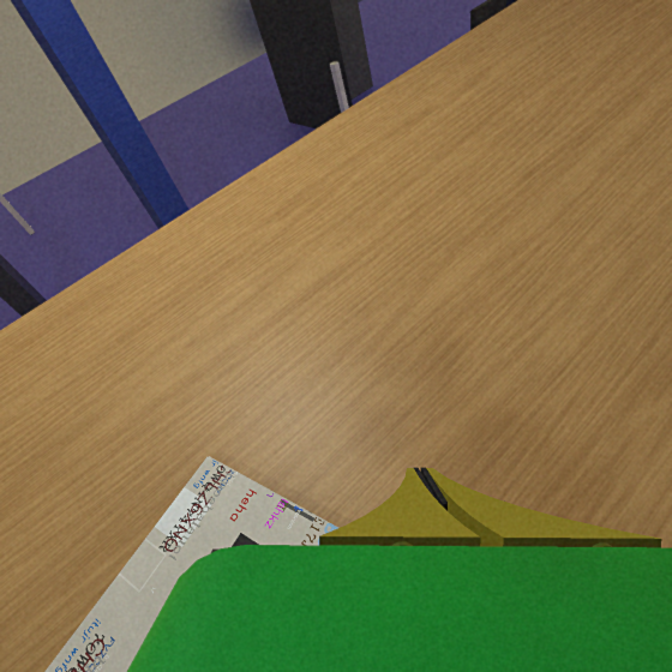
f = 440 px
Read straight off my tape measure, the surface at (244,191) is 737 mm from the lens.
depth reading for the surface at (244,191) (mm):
737
